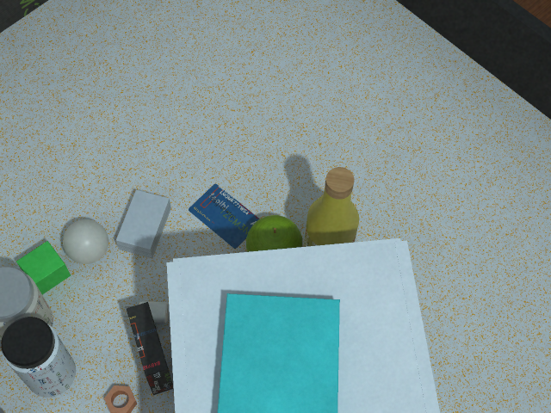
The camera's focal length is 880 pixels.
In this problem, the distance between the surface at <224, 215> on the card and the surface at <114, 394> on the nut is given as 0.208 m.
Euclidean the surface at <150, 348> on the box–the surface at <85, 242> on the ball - 0.133 m
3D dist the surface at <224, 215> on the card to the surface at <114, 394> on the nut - 0.208 m
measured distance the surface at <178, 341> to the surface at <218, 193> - 0.296 m
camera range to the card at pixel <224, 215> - 0.888 m
